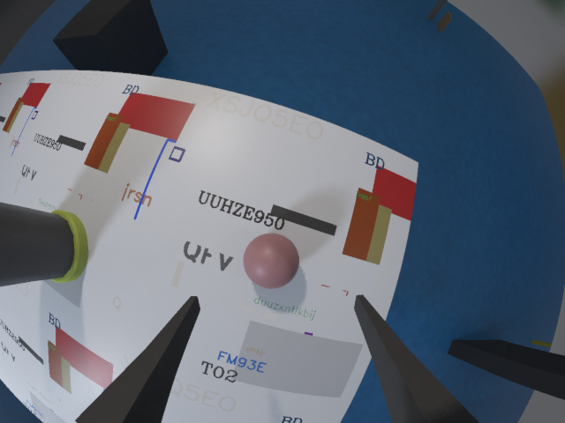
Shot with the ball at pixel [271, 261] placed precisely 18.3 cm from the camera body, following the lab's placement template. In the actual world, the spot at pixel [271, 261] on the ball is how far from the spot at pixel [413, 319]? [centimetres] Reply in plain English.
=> The Euclidean distance from the spot at pixel [271, 261] on the ball to the spot at pixel [413, 319] measures 137.1 cm.
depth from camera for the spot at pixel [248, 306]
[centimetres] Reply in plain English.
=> The scene depth at the spot at pixel [248, 306] is 22.3 cm.
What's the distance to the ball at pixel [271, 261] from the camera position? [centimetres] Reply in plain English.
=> Seen from the camera, the ball at pixel [271, 261] lies at a depth of 18.3 cm.
